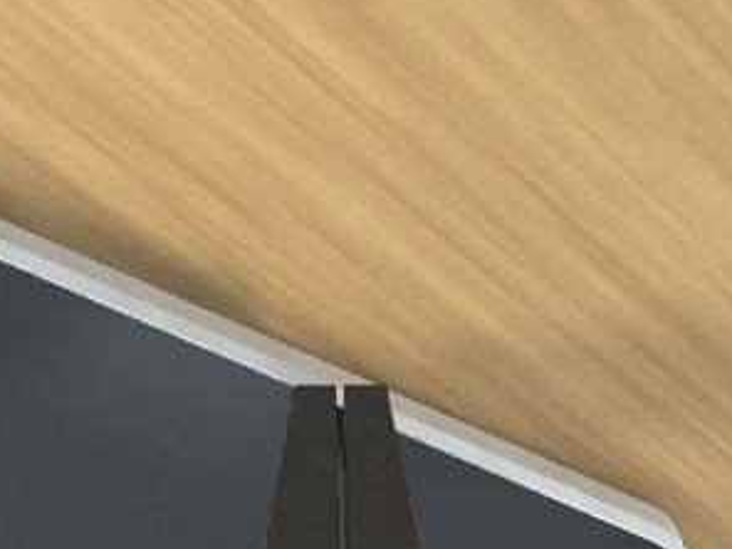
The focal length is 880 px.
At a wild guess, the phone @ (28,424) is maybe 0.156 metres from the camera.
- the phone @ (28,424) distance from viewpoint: 0.124 metres
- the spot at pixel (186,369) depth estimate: 0.12 metres
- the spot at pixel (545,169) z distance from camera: 0.117 metres
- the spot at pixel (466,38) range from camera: 0.11 metres
